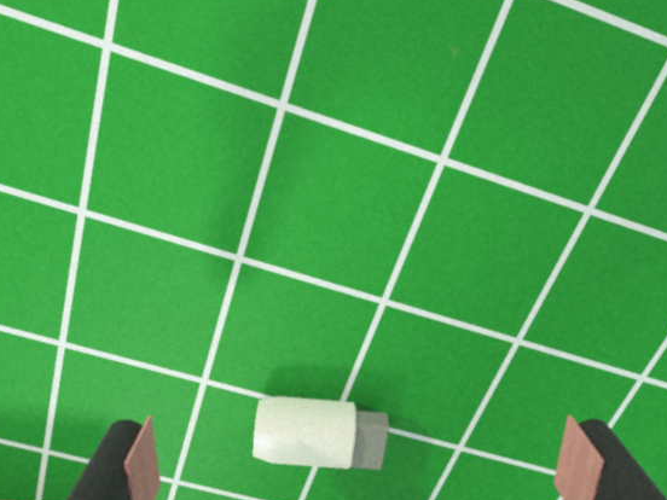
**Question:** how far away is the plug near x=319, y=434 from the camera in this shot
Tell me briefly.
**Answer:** Approximately 6 inches.

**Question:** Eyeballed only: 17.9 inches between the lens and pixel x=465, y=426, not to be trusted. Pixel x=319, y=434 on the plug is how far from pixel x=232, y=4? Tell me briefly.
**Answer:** Straight line: 4.7 inches.

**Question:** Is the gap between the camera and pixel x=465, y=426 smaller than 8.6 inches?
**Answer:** yes

